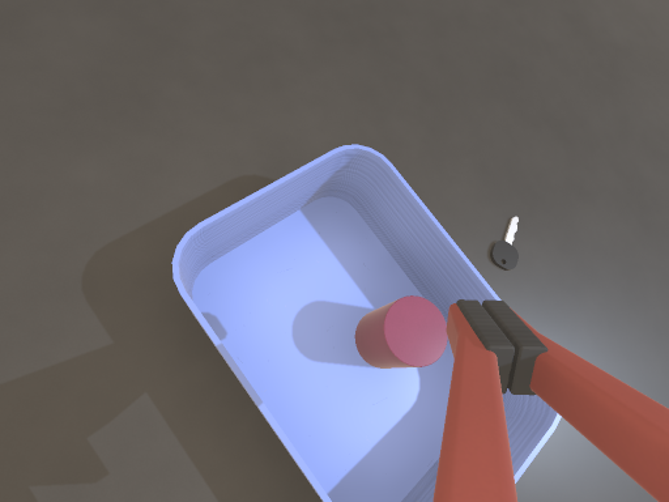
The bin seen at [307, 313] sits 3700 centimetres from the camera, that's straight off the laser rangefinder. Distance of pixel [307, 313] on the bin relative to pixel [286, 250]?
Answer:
3.9 centimetres
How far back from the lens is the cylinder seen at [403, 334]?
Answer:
17.4 centimetres
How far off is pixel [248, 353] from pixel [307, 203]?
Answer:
9.6 centimetres
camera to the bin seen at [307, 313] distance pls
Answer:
About 21.1 centimetres, going by the photo. Is 3700 centimetres a typo?
